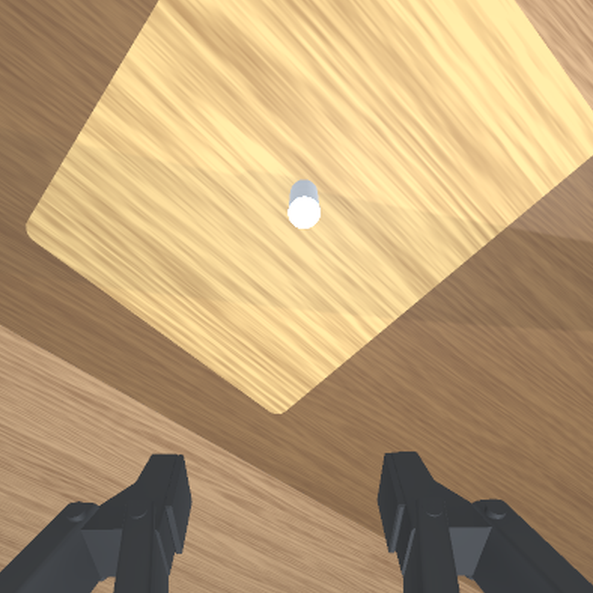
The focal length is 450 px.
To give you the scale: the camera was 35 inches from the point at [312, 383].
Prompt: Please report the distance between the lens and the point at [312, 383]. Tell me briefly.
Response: The point at [312, 383] is at a depth of 35 inches.

